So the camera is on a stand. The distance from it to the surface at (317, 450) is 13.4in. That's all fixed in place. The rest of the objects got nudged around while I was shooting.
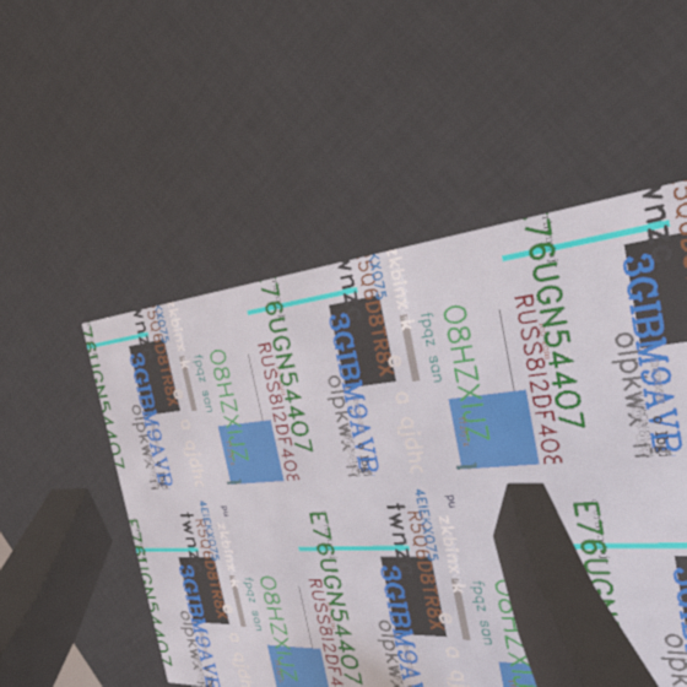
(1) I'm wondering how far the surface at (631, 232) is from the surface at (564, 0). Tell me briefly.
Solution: 4.6in
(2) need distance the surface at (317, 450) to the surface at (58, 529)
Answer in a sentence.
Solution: It comes to 8.3in.
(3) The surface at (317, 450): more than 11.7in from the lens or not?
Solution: Yes
